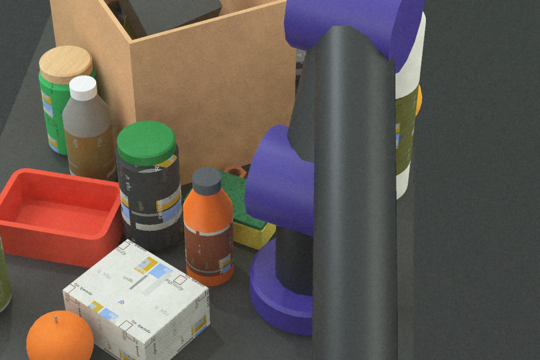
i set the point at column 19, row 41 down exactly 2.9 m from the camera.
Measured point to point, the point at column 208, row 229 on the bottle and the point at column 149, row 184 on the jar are 0.08 m apart.
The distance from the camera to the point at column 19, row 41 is 2.9 m.
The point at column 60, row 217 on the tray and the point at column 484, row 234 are 1.24 m apart.
